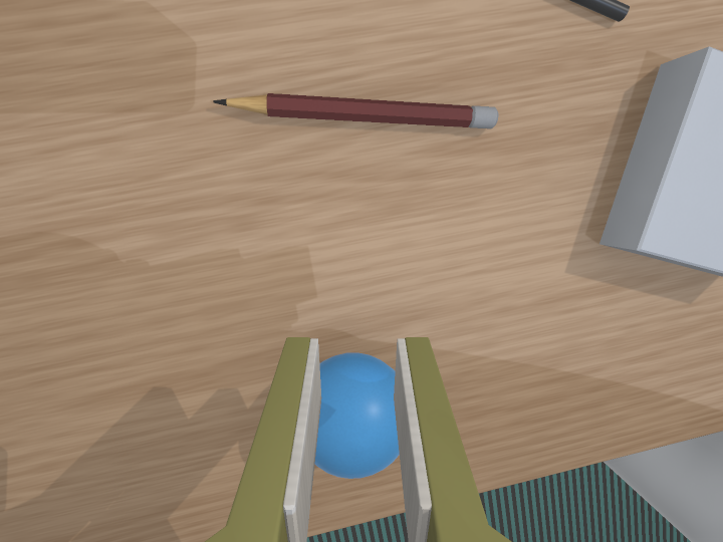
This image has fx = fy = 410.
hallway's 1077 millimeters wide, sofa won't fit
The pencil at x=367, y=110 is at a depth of 143 millimeters.
